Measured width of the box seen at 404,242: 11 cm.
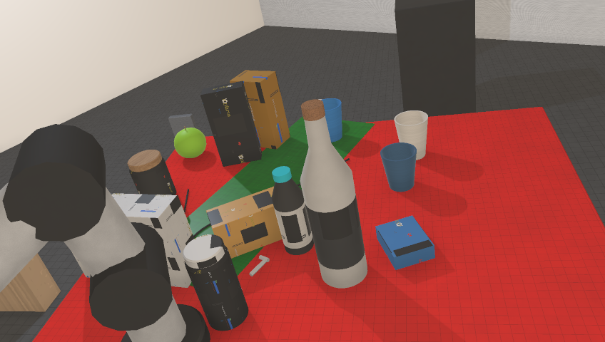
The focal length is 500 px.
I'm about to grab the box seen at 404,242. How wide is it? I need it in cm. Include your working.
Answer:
True size = 11.0 cm (as stated)
There's nothing to calculate: the width is 11.0 cm.
